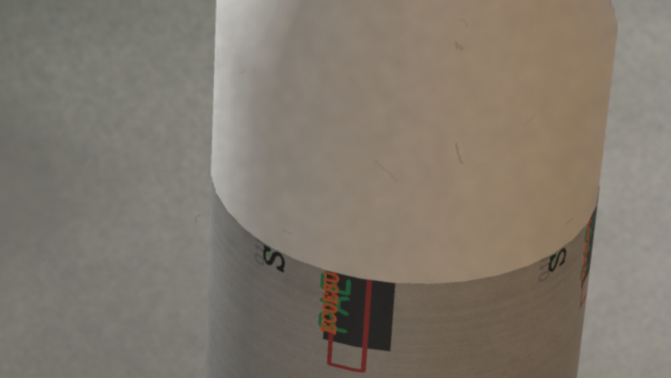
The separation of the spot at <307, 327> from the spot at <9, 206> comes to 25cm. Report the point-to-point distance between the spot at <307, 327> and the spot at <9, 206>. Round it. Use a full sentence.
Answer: The vector from the spot at <307, 327> to the spot at <9, 206> has a length of 25cm.
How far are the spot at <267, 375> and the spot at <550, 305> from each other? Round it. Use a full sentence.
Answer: A string stretched from the spot at <267, 375> to the spot at <550, 305> would measure 5cm.
